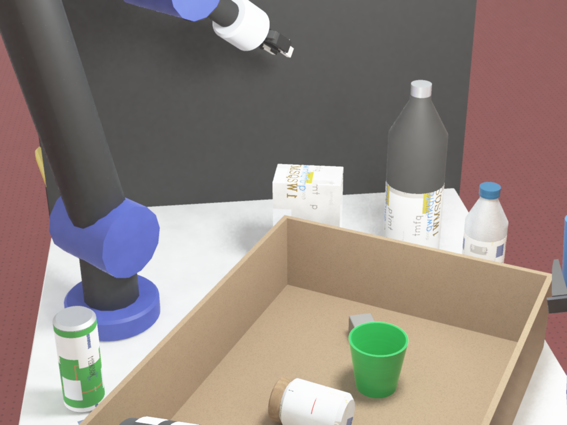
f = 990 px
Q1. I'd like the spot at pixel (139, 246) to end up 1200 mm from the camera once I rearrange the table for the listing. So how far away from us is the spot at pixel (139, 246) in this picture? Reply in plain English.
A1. Its depth is about 1366 mm.

